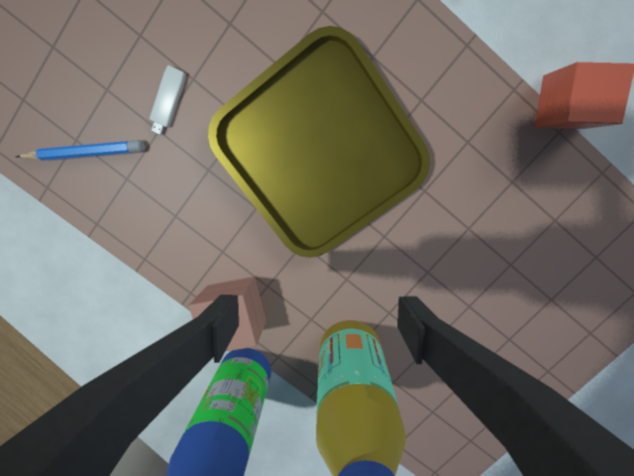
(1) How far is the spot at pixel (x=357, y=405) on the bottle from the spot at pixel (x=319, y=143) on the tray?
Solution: 17 cm
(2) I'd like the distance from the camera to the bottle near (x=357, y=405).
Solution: 18 cm
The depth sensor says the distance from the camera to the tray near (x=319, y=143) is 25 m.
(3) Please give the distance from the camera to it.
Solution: About 25 cm, going by the photo. Is 25 m a typo?
